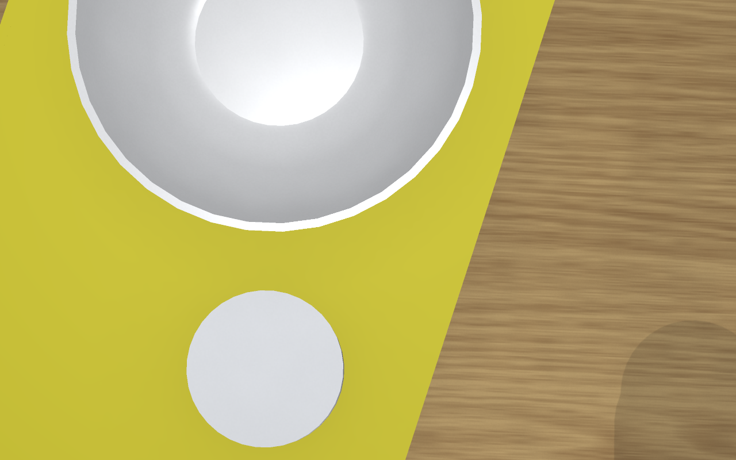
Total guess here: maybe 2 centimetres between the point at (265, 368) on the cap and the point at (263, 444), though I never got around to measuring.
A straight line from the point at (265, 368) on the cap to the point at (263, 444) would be 3 centimetres long.
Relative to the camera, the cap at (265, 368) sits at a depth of 83 centimetres.
